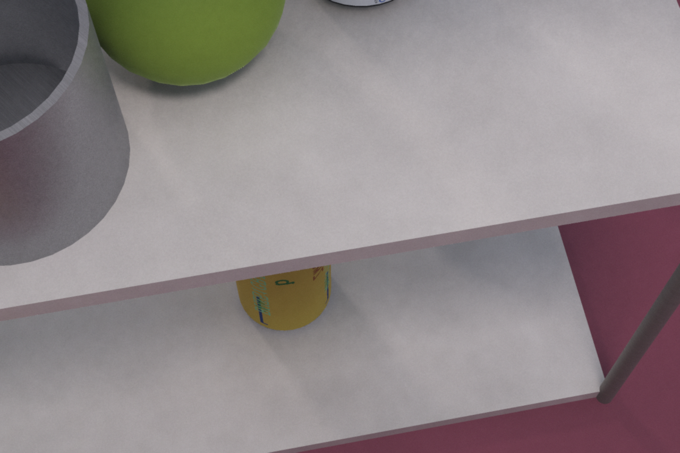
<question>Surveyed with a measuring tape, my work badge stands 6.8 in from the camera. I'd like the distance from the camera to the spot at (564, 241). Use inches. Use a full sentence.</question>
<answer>The spot at (564, 241) is at a depth of 26.6 in.</answer>
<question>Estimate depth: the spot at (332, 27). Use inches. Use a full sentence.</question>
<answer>The range from the camera to the spot at (332, 27) is 17.3 in.</answer>
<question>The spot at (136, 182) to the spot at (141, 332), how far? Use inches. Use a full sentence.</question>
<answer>From the spot at (136, 182) to the spot at (141, 332) it is 9.6 in.</answer>
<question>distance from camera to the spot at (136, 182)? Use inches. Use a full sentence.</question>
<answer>The spot at (136, 182) sits 16.1 in from the camera.</answer>
